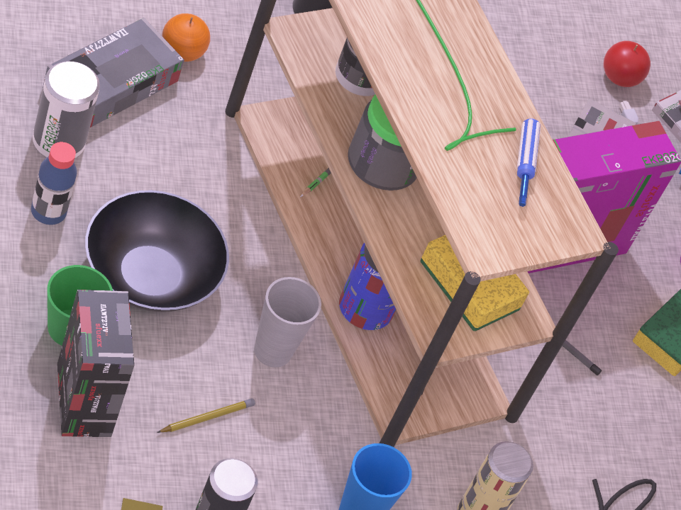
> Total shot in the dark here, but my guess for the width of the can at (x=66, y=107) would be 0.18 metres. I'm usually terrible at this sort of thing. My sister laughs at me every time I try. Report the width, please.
around 0.06 metres
